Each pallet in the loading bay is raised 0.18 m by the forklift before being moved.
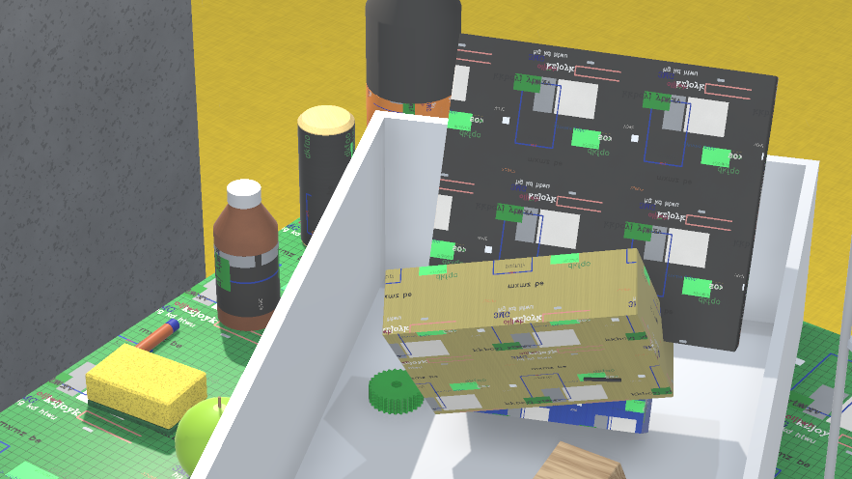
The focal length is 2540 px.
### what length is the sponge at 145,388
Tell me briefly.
Somewhere around 0.09 m.

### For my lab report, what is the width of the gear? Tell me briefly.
Something like 0.04 m.

